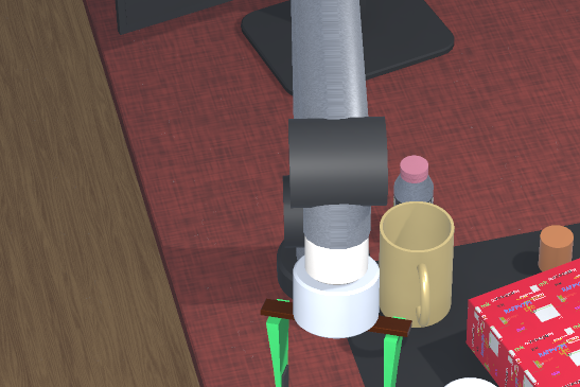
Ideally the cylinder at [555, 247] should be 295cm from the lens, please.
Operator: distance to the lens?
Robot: Somewhere near 254cm.
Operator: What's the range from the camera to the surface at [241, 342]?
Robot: Maybe 250cm.
